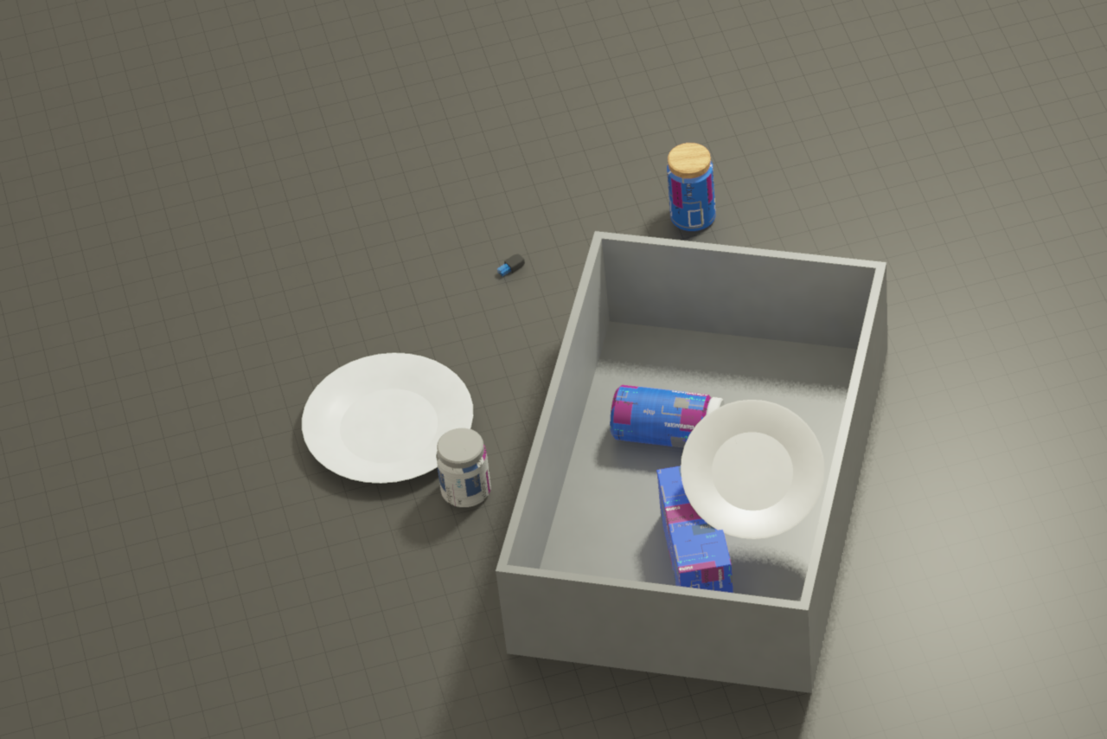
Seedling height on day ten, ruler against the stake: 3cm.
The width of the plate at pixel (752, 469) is 18cm.
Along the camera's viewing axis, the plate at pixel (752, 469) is 519cm out.
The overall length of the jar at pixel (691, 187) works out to 13cm.
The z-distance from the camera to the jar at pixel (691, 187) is 558cm.
